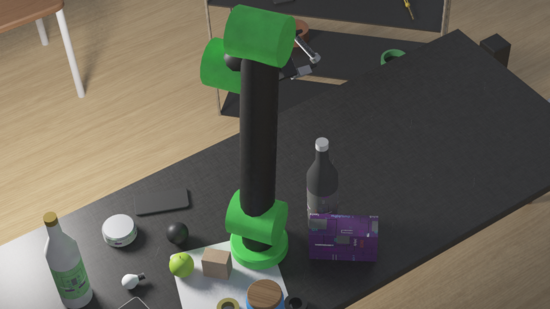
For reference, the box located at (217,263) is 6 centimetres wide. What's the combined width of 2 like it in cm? 12 centimetres
